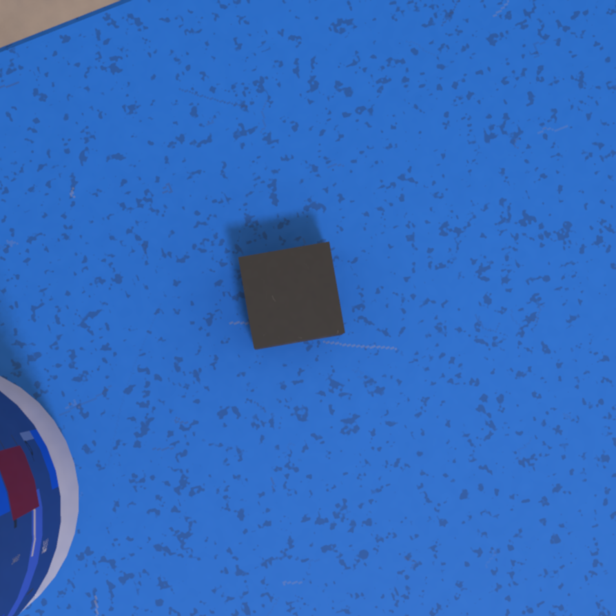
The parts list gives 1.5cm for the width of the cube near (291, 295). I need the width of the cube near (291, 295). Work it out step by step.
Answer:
True size = 1.5 cm (as stated)
No estimate is needed, so the answer is 1.5 cm.
